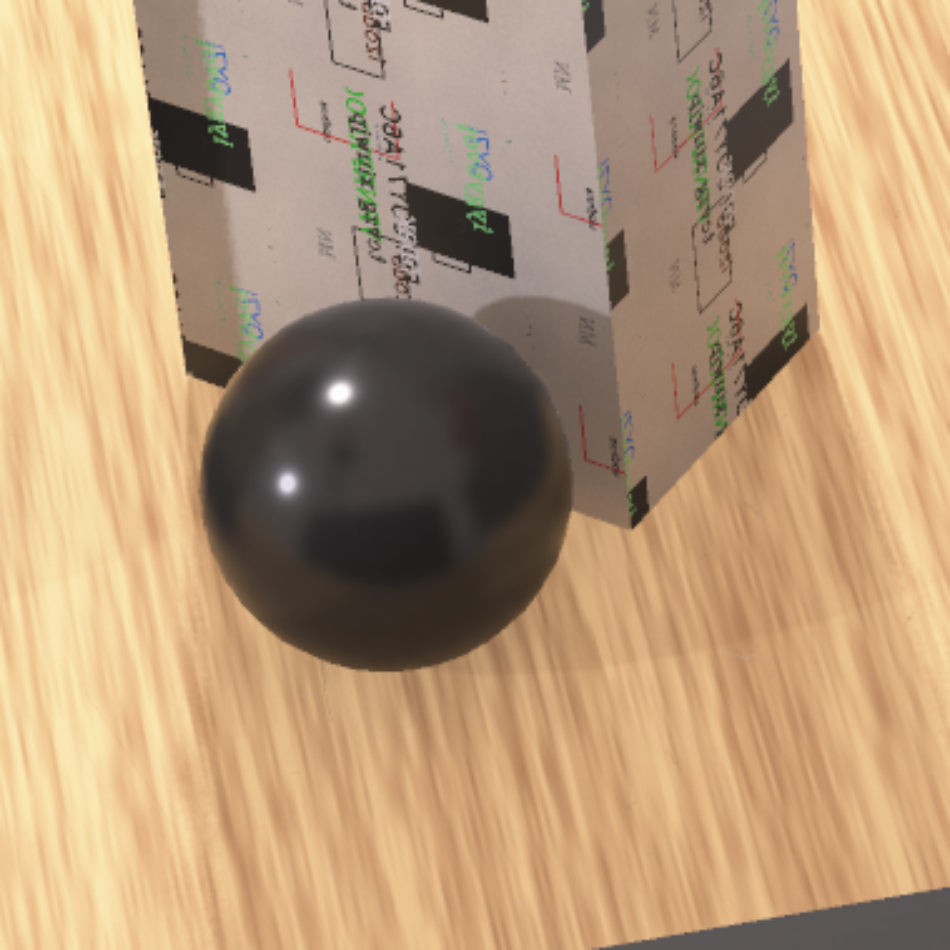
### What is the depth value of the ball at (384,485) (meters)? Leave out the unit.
1.25

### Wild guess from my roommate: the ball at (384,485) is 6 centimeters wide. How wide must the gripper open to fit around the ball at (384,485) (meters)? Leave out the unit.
0.07

